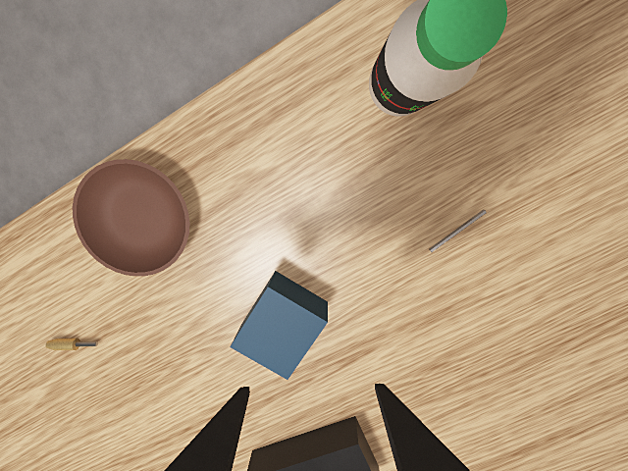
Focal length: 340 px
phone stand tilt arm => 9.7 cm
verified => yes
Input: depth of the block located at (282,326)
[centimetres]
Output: 24.7
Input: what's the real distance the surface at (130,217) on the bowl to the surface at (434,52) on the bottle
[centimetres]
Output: 23.6
